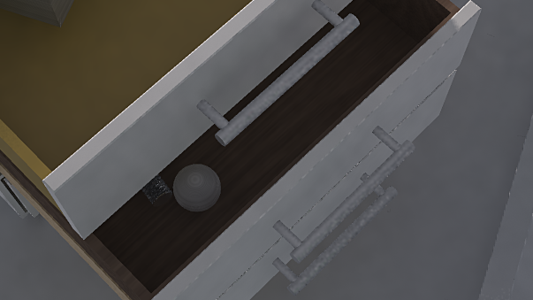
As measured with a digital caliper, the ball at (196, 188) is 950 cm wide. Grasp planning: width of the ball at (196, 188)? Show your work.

950 cm can't be right, so I'll go by the picture.
Distance: about 76.2 cm
Endpoints: (173, 187), (220, 187)
Span in pixels = 220 - 173 = 47 px
Focal length: about 930 px
Actual span = distance * span in pixels / focal length = 76.2 * 47 / 930 = 3.9 cm
